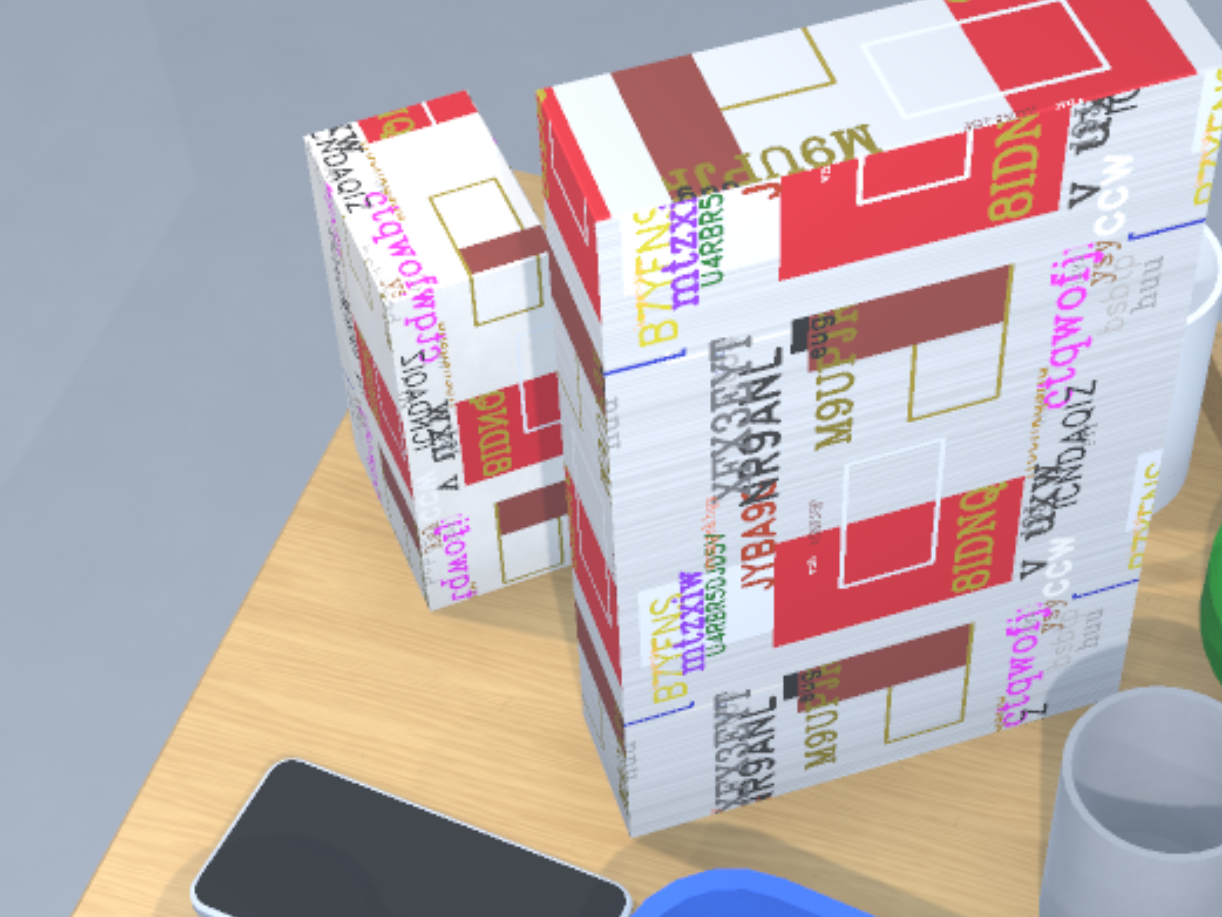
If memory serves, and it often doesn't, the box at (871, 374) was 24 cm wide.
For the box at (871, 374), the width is 20.5 cm.
